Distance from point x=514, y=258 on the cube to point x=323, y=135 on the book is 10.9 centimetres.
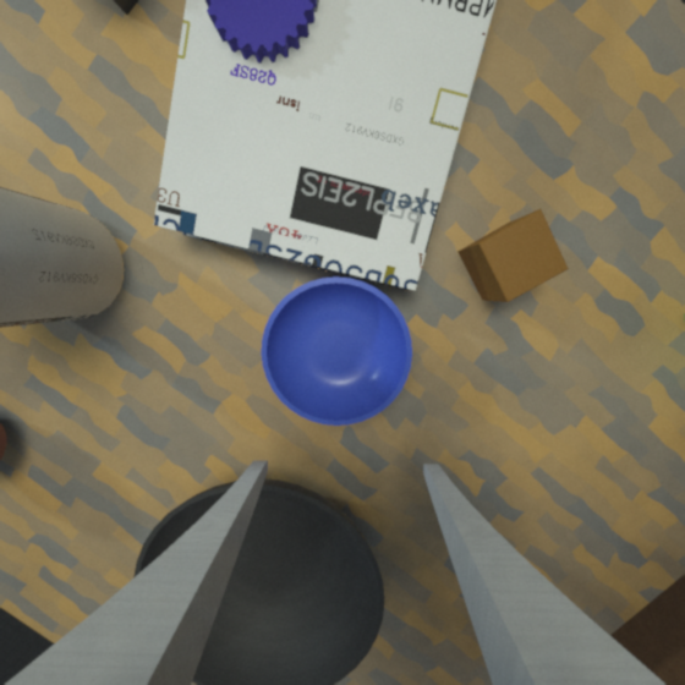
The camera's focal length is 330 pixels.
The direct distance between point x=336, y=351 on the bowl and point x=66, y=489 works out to 20.6 centimetres.
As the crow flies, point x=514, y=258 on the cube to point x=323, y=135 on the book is 10.9 centimetres.
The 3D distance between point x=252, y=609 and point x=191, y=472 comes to 10.3 centimetres.
